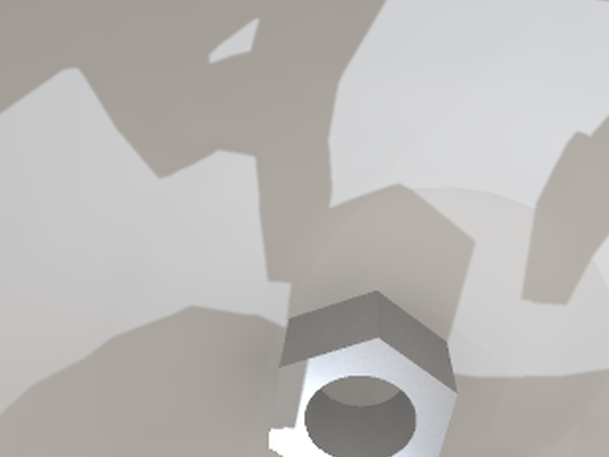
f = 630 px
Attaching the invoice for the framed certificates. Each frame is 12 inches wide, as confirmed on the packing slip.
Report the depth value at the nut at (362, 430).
About 5 inches
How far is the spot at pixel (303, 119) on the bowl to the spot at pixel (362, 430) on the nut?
About 2.5 inches
